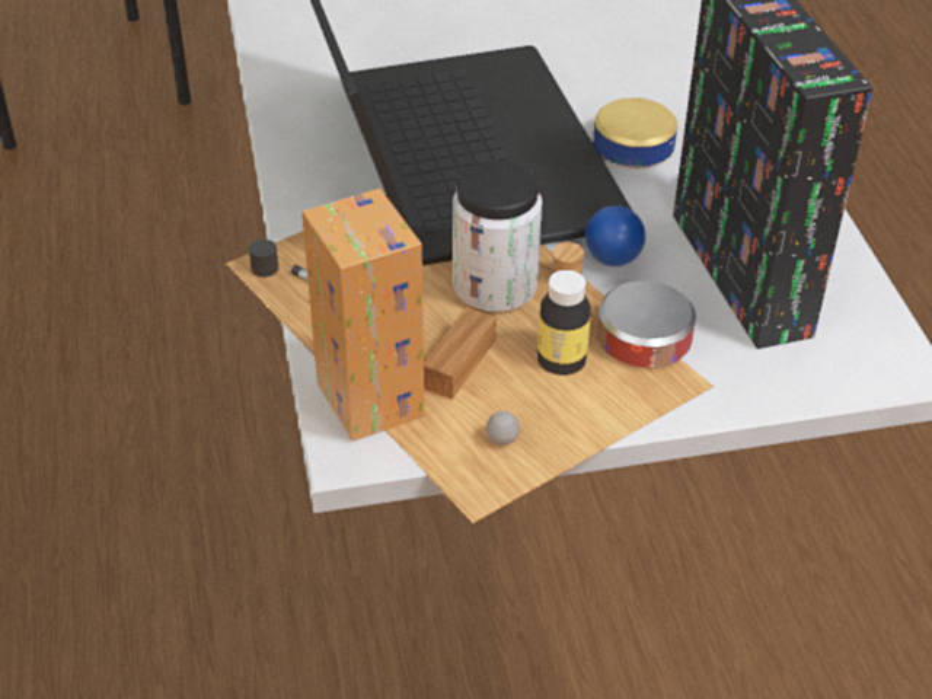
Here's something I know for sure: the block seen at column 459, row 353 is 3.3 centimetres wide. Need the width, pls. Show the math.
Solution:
Actual size ≈ 3.3 cm, as given
Answer: 3.3 cm
